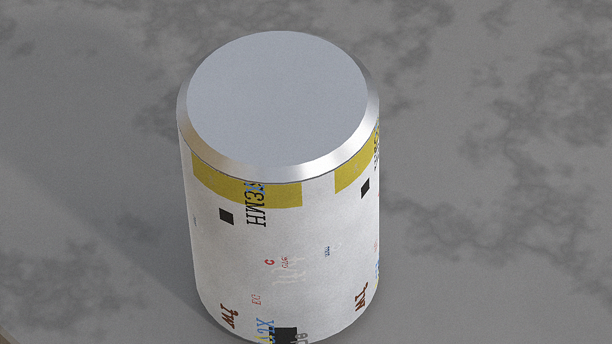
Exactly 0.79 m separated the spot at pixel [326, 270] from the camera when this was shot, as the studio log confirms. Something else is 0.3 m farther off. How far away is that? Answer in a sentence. Going by the figure you gave, it's 1.09 m.
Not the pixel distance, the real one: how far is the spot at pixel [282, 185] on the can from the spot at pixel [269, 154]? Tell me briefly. 0.012 m
